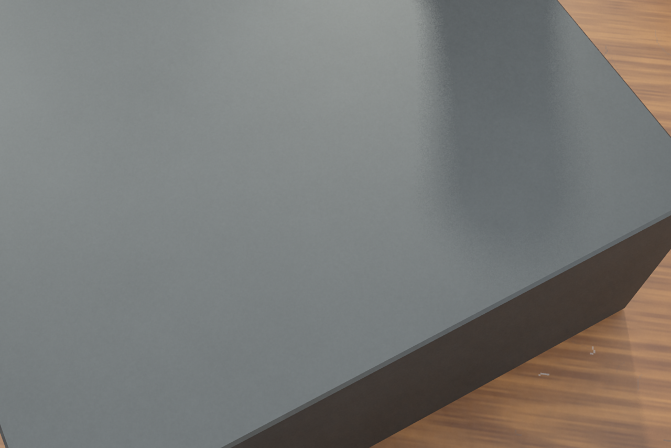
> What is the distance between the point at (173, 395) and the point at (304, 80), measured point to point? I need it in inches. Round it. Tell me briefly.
Going straight from the point at (173, 395) to the point at (304, 80) covers 3 inches.
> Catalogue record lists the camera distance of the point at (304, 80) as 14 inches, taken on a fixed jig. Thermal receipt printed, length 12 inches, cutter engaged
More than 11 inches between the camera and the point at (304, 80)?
Yes.
